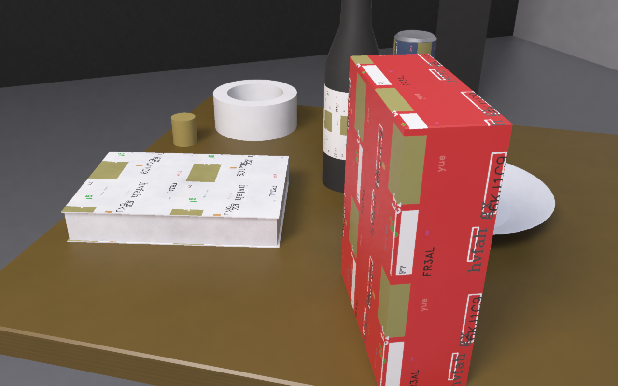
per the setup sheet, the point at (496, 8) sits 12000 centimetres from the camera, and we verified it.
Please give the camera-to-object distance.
I think there's been a mix-up: it looks like 417.8 centimetres, not 12000 centimetres.
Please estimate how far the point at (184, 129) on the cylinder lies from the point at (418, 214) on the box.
~48.4 centimetres
